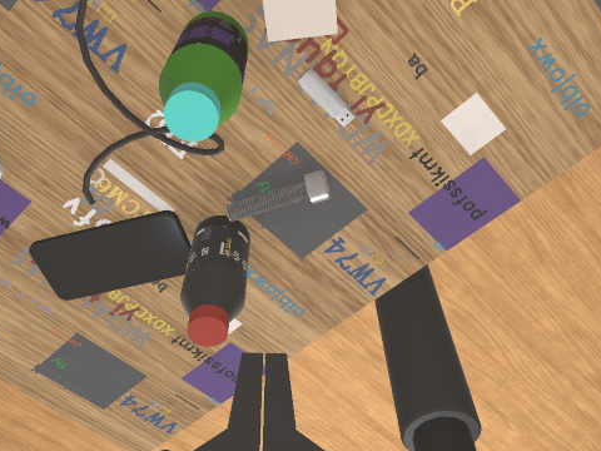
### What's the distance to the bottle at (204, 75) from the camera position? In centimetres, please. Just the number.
32.8

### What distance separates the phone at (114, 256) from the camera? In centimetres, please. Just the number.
52

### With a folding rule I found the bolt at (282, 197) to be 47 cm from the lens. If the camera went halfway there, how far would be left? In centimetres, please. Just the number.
23.5

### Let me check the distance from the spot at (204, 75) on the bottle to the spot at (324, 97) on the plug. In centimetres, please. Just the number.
13.1

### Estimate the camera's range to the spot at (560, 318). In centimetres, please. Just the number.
152.2

